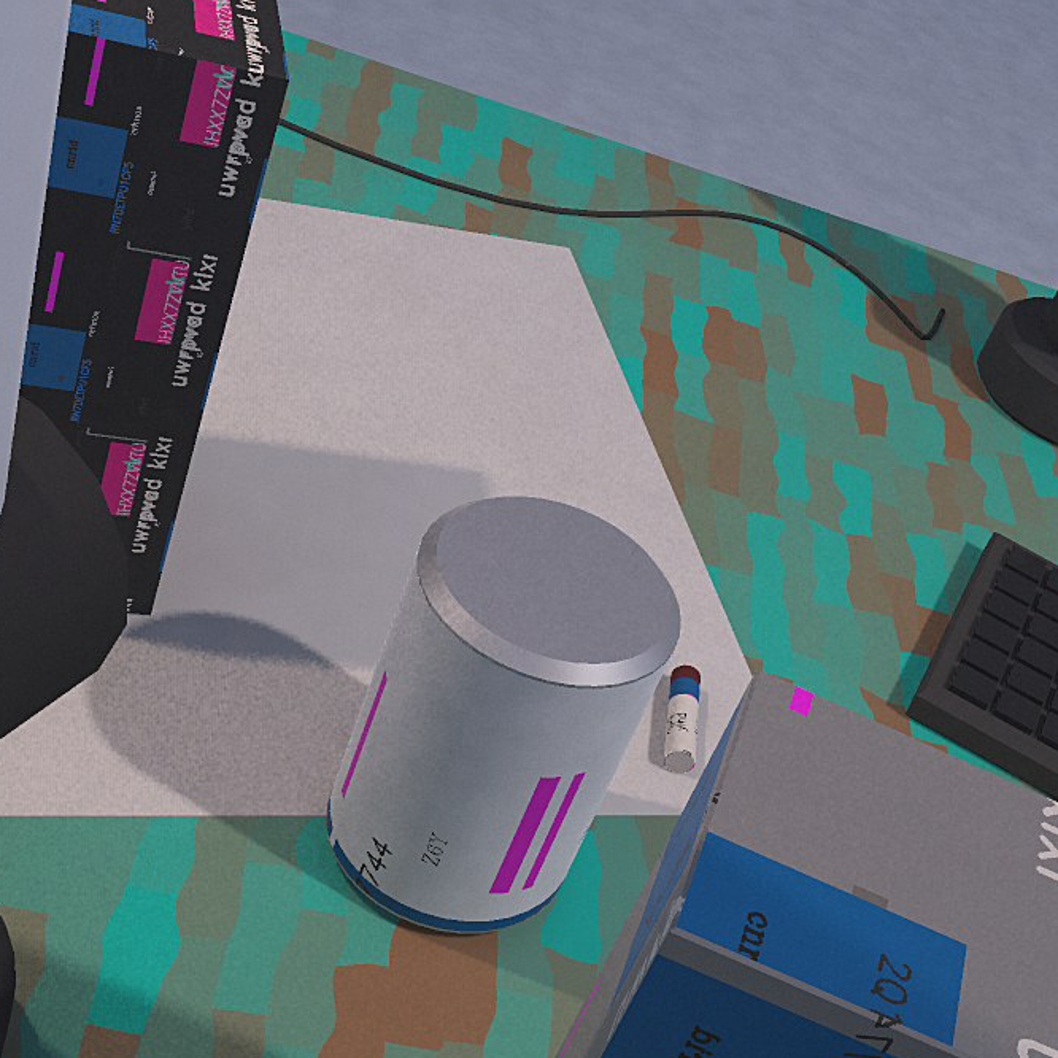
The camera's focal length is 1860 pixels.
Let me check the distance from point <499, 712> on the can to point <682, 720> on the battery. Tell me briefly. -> They're about 0.154 m apart.
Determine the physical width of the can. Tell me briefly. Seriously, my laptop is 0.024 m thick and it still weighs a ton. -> Roughly 0.07 m.
